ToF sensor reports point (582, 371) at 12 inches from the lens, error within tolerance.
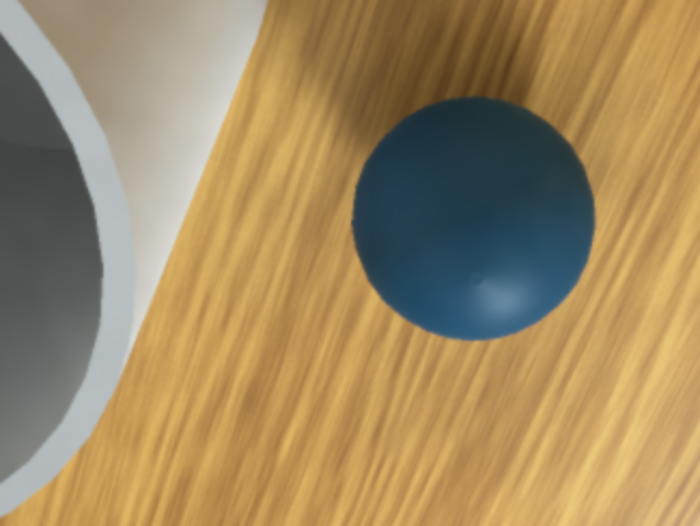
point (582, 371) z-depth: 12 inches
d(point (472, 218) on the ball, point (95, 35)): 4 inches
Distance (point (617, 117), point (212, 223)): 4 inches
